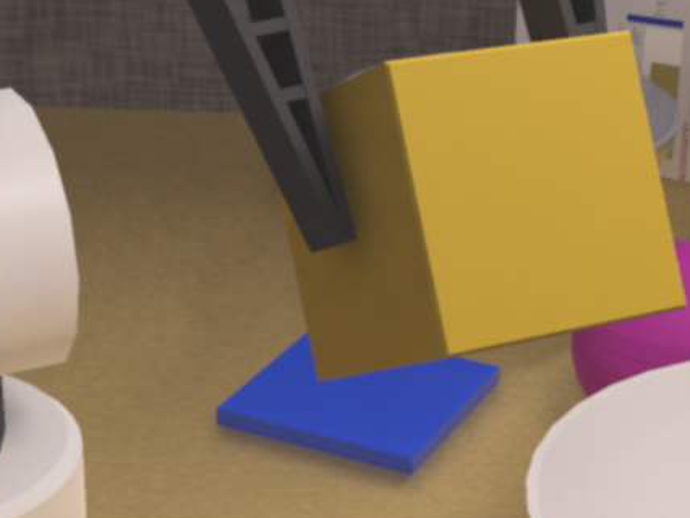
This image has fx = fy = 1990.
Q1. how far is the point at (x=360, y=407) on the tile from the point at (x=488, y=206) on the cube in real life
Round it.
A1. Around 47 centimetres

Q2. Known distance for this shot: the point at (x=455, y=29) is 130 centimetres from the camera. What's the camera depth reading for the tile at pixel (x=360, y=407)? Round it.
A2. Around 72 centimetres

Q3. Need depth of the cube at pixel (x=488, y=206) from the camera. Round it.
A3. Around 25 centimetres

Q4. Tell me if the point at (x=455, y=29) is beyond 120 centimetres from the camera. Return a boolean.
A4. True

